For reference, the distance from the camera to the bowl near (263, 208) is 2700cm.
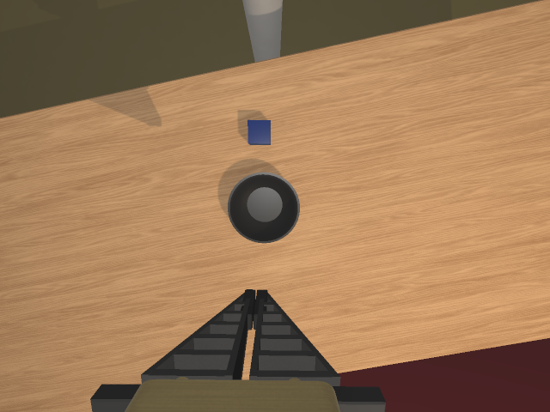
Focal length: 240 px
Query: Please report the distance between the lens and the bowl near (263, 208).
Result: Roughly 36.9cm. The 2700cm figure must have the wrong number or unit.
